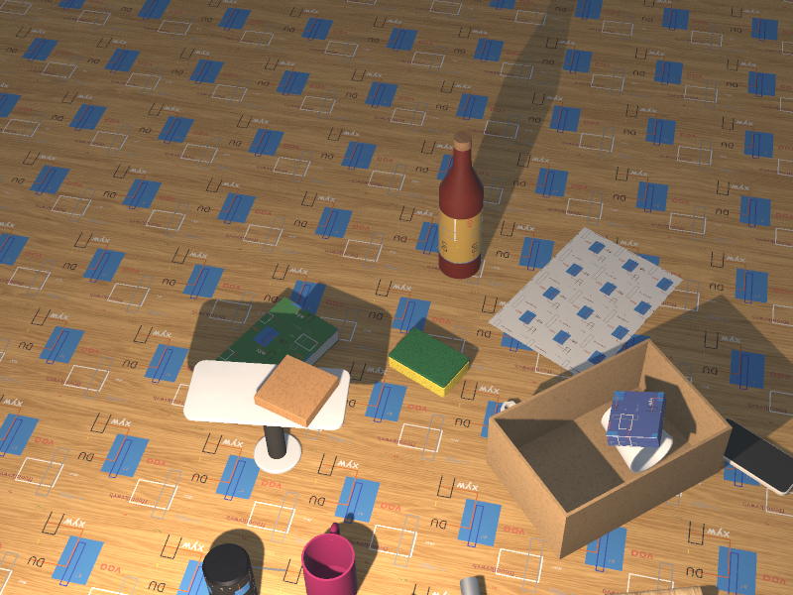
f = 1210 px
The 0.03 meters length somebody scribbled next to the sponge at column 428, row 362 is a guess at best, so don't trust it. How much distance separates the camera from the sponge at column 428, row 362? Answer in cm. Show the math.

Real span ≈ 12.0 cm
Endpoints: (399, 344), (459, 379)
Span in pixels = √((459 - 399)² + (379 - 344)²) = 69 px
Distance from the camera = focal length · real span / span in pixels = 1210 · 12.0 / 69 = 210.4 cm
